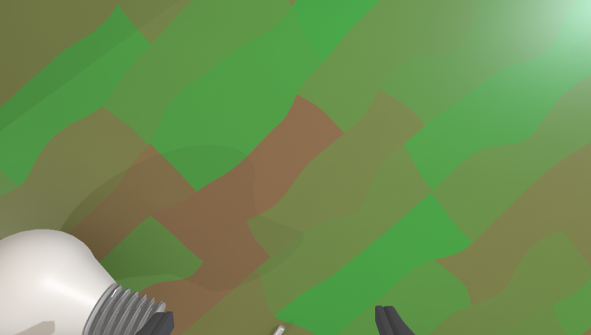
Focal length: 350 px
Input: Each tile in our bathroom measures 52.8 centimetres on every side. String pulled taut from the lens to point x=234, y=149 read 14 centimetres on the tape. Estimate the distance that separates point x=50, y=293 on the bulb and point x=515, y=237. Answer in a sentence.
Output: The straight-line distance between point x=50, y=293 on the bulb and point x=515, y=237 is 17.5 centimetres.
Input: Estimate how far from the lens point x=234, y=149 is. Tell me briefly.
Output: The depth of point x=234, y=149 is 14 centimetres.
